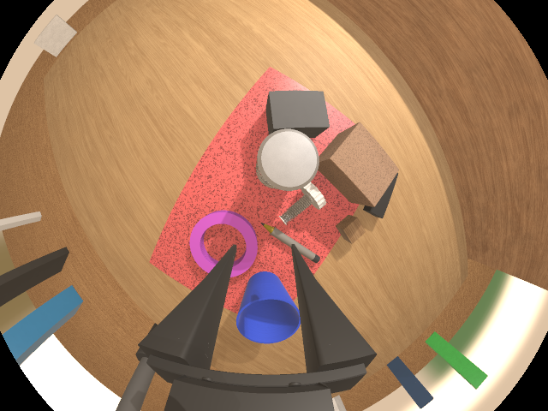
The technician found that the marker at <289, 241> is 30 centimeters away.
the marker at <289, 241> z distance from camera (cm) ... 30
